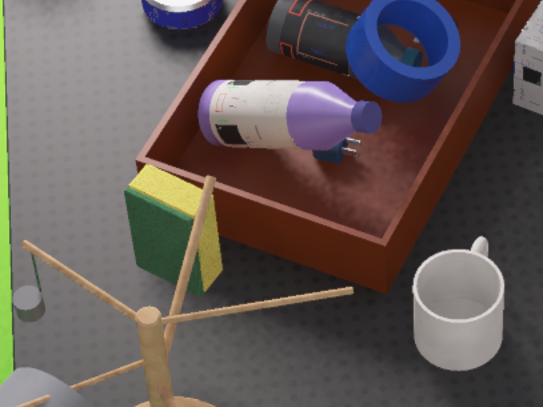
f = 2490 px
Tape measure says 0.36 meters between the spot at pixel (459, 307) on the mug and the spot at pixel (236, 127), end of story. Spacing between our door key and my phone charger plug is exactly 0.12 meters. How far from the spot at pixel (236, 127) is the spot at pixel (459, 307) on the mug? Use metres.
0.36 meters
